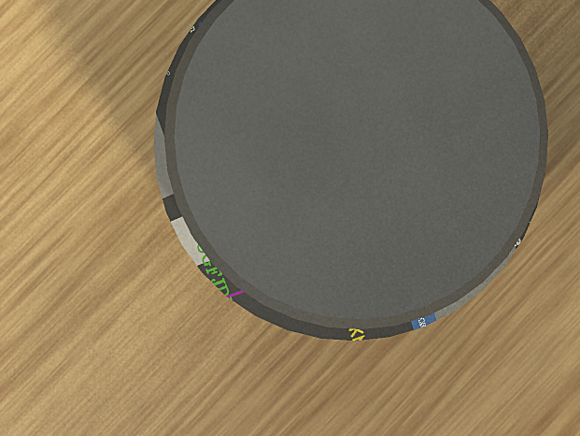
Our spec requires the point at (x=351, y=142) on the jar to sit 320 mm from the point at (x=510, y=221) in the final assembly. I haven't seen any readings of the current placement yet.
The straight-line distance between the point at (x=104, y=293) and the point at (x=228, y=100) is 108 mm.
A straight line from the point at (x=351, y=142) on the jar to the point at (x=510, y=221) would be 34 mm long.
